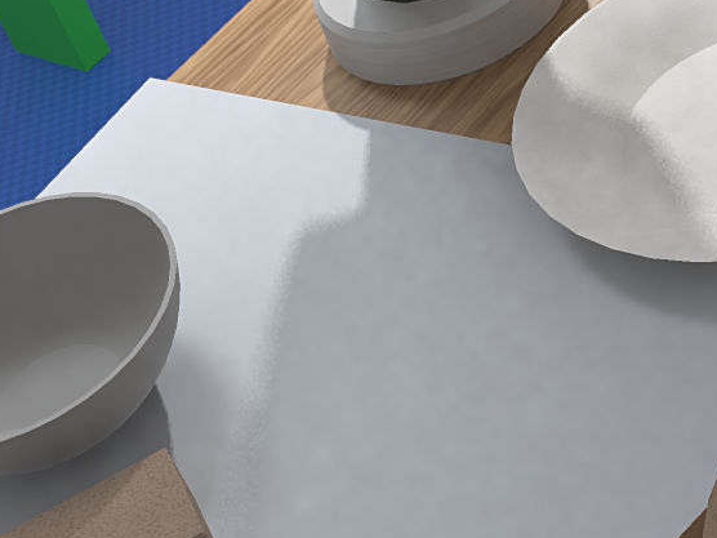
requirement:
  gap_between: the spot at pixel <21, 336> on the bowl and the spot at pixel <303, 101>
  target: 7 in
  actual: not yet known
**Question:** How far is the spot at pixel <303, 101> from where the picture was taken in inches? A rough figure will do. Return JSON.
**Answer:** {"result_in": 40}

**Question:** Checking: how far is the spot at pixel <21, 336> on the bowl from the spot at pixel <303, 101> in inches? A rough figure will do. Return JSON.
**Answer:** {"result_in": 8}

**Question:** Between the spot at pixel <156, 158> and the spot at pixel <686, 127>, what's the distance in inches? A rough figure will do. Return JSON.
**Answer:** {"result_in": 11}

